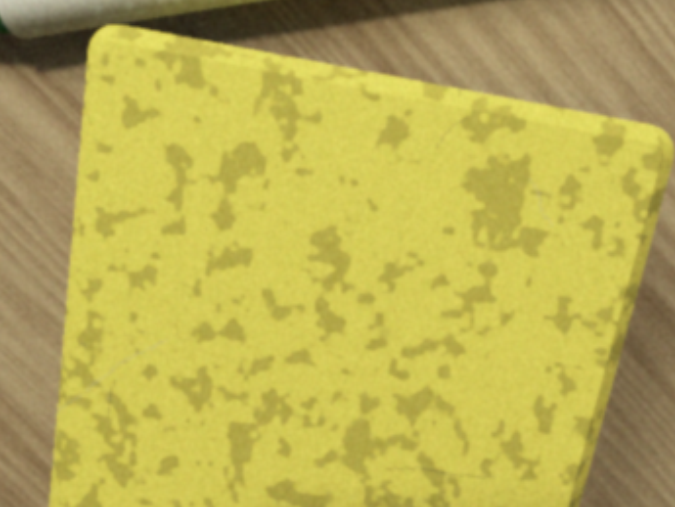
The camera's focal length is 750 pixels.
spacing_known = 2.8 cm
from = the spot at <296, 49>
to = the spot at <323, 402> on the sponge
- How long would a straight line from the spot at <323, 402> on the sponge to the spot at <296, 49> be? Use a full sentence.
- The vector from the spot at <323, 402> on the sponge to the spot at <296, 49> has a length of 2.8 cm.
